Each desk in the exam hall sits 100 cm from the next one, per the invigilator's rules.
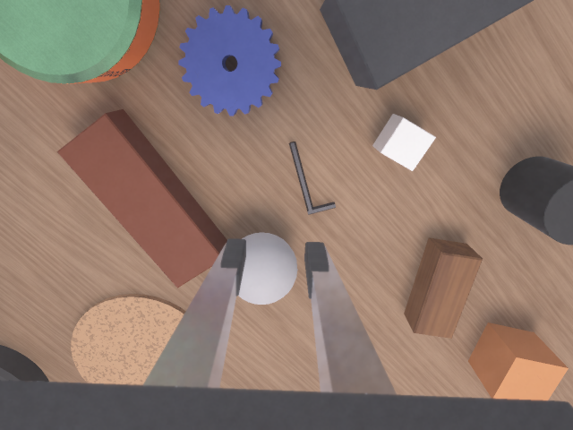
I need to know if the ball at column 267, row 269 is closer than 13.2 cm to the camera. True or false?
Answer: False
